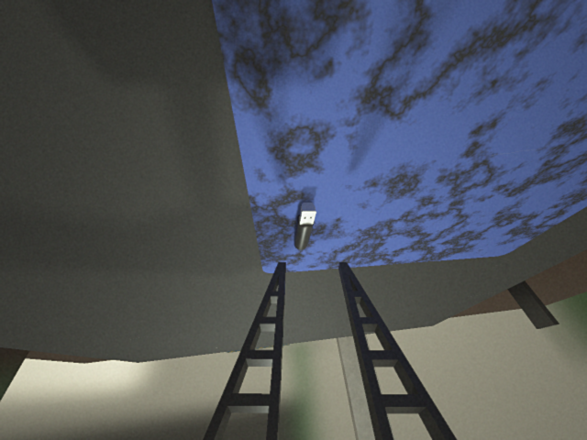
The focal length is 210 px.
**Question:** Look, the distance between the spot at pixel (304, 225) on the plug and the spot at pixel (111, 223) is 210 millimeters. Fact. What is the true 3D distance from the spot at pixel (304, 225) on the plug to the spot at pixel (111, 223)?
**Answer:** 210 millimeters.

